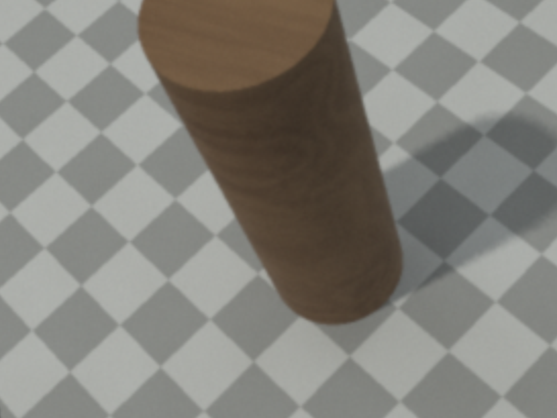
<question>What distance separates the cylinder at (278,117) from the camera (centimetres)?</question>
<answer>That's 14.4 centimeters.</answer>
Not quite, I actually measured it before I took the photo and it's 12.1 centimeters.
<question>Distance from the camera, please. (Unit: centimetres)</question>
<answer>The depth is 12.1 centimeters.</answer>
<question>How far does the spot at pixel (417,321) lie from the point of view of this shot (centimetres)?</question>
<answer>17.3 centimeters.</answer>
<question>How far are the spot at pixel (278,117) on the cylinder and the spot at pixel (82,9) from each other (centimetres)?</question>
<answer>11.6 centimeters</answer>
